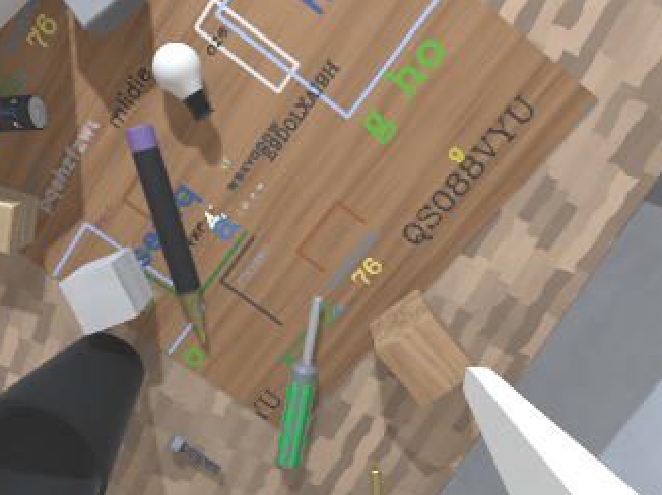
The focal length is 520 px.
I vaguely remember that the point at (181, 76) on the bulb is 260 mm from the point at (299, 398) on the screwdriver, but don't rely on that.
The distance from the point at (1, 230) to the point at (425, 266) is 232 mm.
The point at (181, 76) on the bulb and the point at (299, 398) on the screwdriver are 190 mm apart.
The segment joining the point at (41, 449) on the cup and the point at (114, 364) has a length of 62 mm.
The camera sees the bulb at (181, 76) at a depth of 247 mm.
